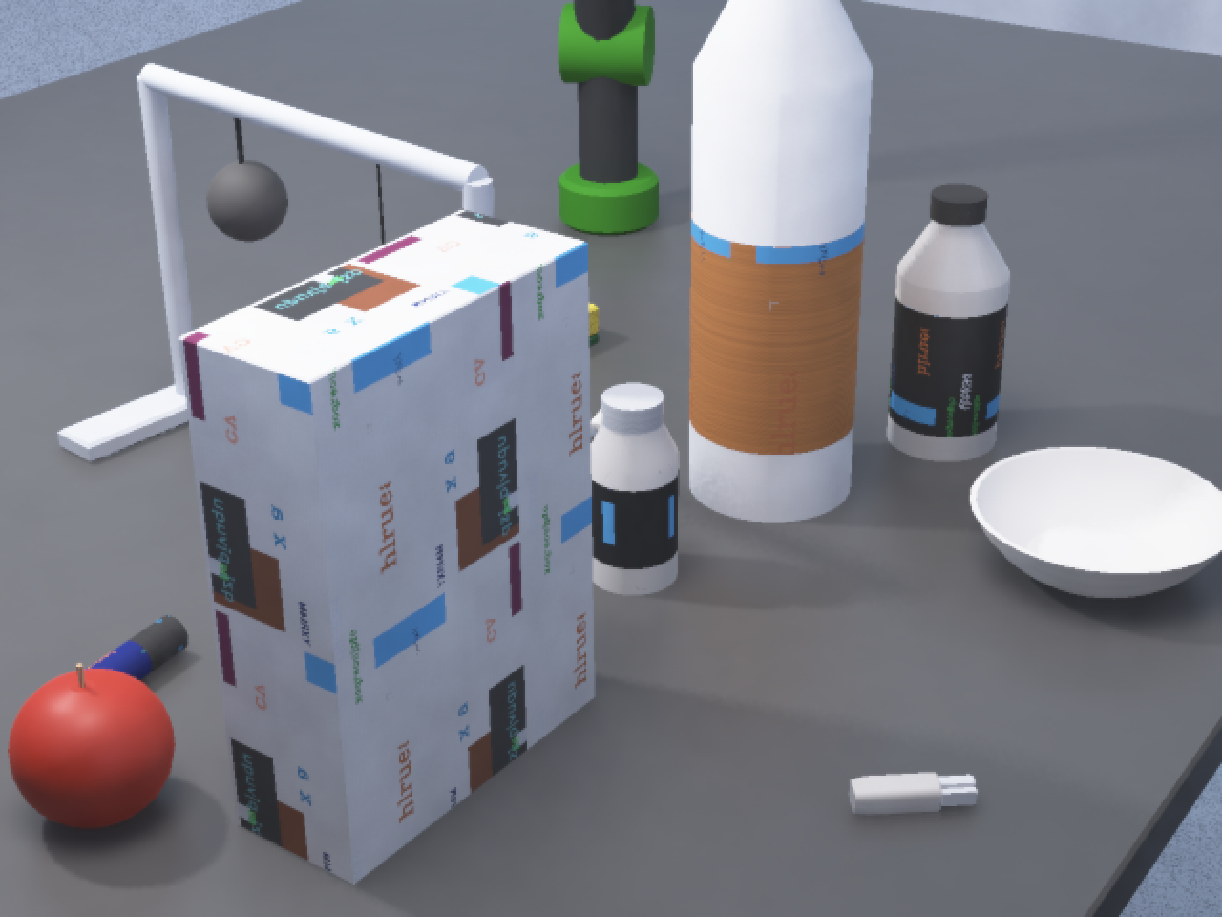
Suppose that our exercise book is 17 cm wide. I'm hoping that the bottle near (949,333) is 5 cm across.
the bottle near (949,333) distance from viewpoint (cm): 106.8
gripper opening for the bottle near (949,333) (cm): 6
